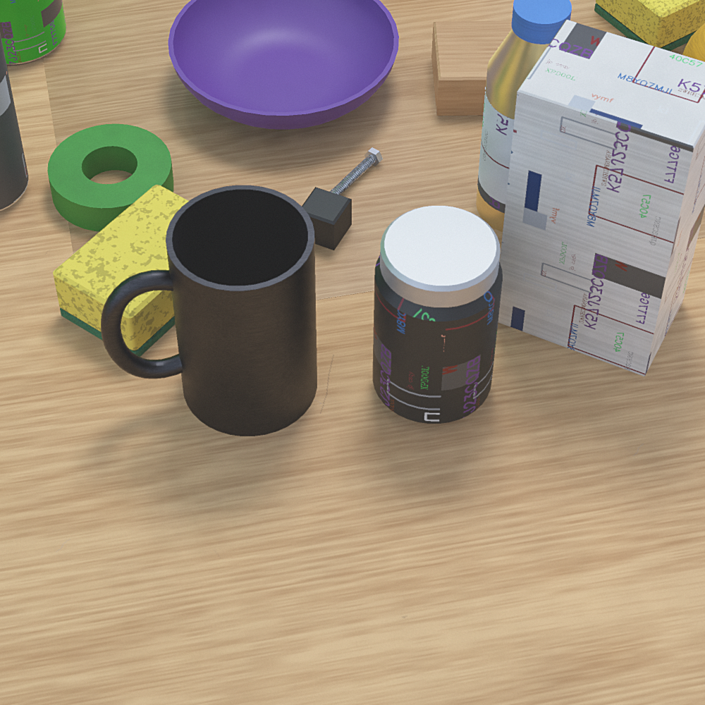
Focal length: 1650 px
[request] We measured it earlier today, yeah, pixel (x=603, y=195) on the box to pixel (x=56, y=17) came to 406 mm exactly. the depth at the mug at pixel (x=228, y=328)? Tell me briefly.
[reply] It's 780 mm away.
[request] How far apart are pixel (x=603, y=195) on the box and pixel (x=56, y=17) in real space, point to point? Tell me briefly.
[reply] I get 406 mm.
